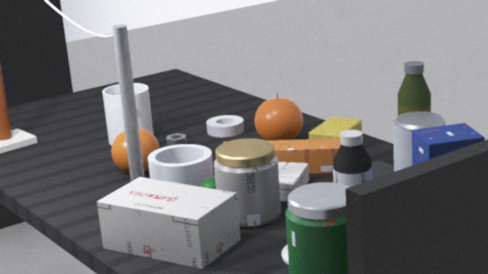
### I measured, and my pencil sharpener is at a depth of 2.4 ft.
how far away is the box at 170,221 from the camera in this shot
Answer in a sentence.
The distance between the lens and the box at 170,221 is 4.1 ft.

